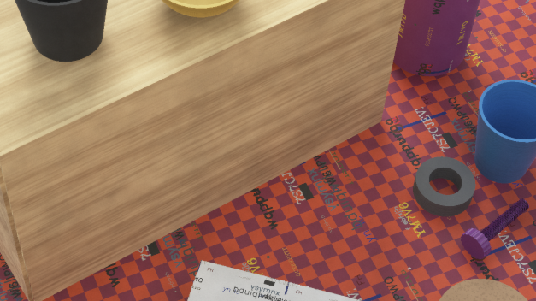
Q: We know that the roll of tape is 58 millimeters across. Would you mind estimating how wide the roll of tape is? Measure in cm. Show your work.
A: Actual size = 5.8 cm (from the question)
So the width is 5.8 cm.
